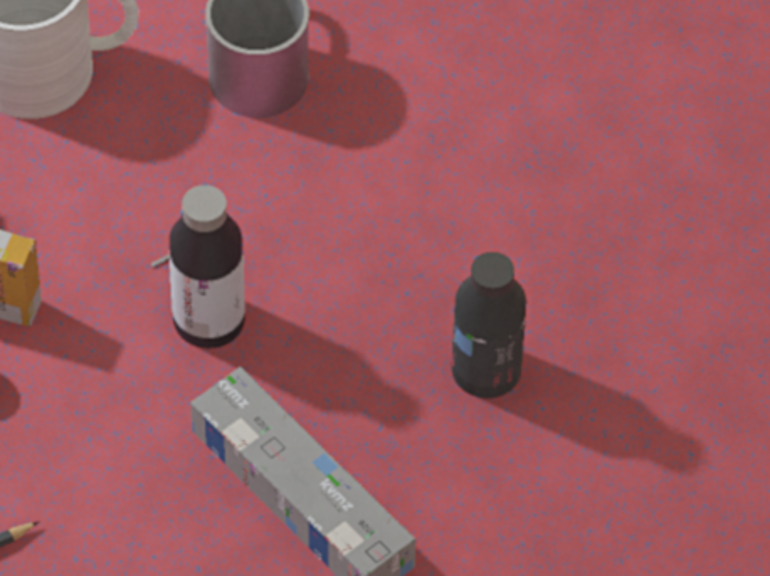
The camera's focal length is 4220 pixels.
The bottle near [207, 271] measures 5 centimeters across.
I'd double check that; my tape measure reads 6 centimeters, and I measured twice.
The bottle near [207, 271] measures 6 centimeters across.
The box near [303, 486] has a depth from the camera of 346 centimeters.
